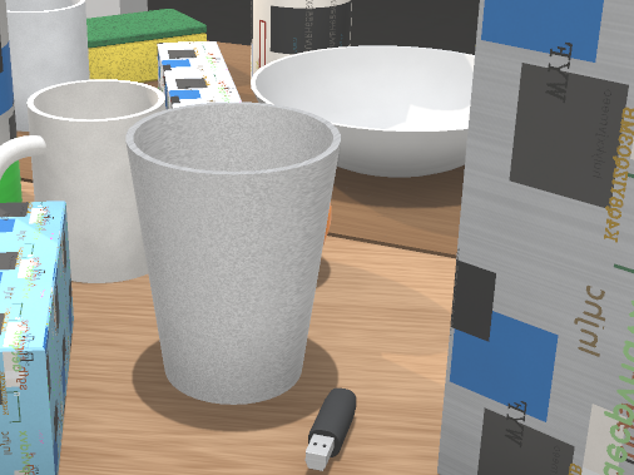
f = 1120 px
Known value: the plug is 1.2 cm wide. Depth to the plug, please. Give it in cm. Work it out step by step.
Actual size ≈ 1.2 cm (as stated)
Endpoints: (313, 422), (344, 435)
Size in the image = √((344 − 313)² + (435 − 422)²) = 34 px
Distance from the camera = focal length × actual size / size in the image = 1120 × 1.2 / 34 = 39.5 cm
